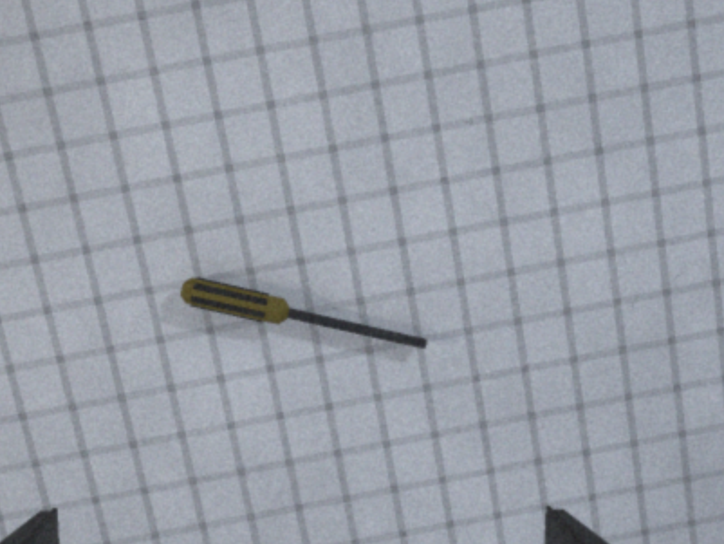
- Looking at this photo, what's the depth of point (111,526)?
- 32.4 cm
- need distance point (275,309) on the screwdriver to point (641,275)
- 16.6 cm
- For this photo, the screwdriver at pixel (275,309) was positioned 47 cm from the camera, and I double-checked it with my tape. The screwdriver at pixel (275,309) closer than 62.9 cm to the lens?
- yes
